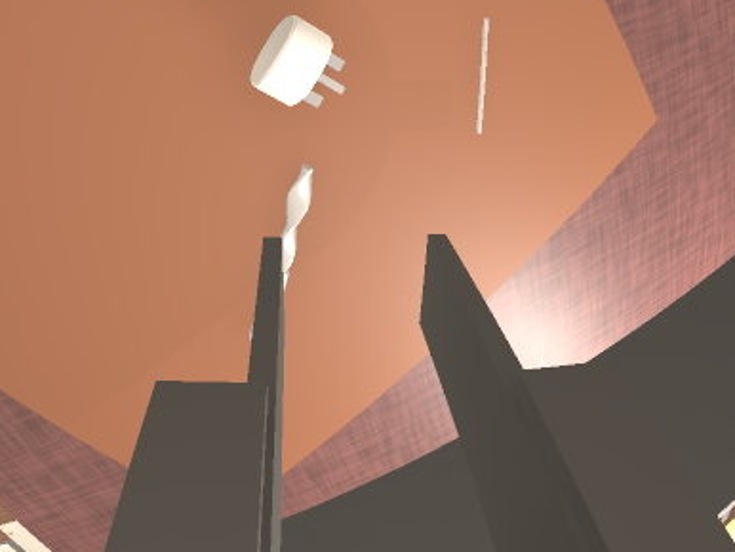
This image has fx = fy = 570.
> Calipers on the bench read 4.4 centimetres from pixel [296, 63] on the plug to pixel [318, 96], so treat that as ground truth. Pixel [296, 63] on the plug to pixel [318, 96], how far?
4.4 centimetres.
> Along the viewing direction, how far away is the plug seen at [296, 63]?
Around 27.7 centimetres.
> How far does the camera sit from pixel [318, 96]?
Around 32 centimetres.
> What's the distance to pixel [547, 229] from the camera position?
Around 45.4 centimetres.
